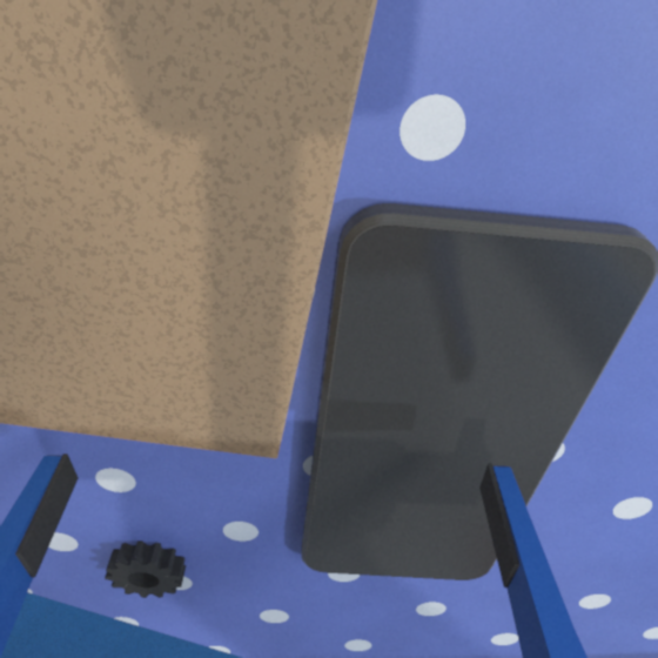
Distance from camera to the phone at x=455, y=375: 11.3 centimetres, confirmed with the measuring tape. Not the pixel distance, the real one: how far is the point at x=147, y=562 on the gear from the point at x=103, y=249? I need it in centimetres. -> Approx. 11.9 centimetres.
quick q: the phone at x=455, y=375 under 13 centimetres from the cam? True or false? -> True.
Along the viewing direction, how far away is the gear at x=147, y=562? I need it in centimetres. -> Approx. 16.3 centimetres.
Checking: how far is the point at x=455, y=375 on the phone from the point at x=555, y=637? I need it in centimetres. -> Approx. 4.9 centimetres.
